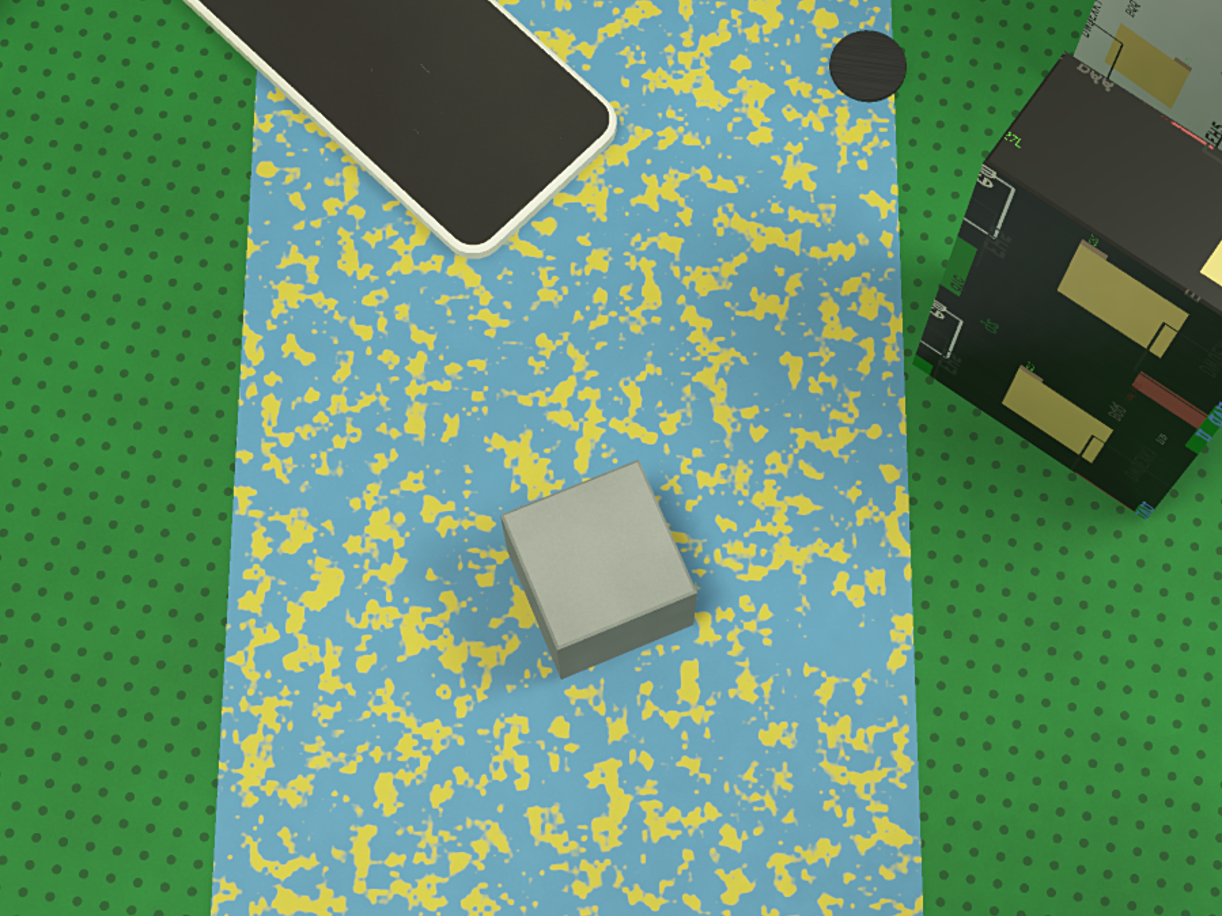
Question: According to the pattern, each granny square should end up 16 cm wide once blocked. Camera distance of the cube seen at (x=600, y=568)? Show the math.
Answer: Real size ≈ 4.5 cm
Endpoints: (528, 598), (672, 538)
Size in the image = √((672 - 528)² + (598 - 538)²) = 156 px
Focal length ≈ 2340 px
Distance = focal length · real size / size in the image = 2340 · 4.5 / 156 = 67.5 cm
